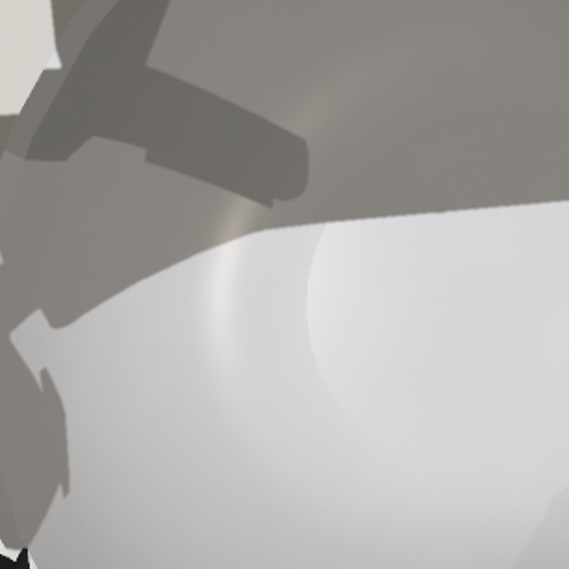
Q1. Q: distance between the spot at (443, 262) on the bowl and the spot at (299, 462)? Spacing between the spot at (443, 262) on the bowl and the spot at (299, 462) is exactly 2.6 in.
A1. 2.6 in

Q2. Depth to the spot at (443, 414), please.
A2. 8.8 in

